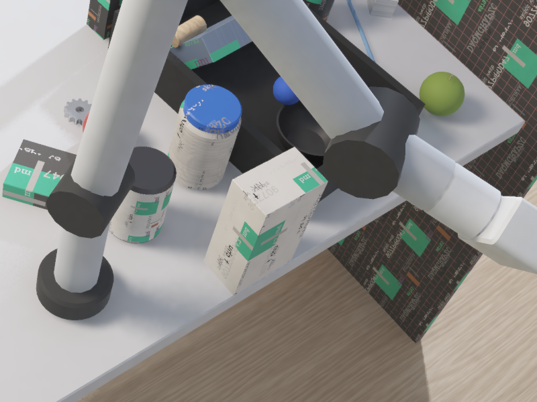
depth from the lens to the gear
around 138cm
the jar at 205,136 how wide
around 8cm
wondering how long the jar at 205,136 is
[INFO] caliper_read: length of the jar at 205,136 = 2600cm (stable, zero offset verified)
Roughly 14cm. The 2600cm figure must have the wrong number or unit.
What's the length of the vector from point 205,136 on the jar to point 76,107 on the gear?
around 22cm
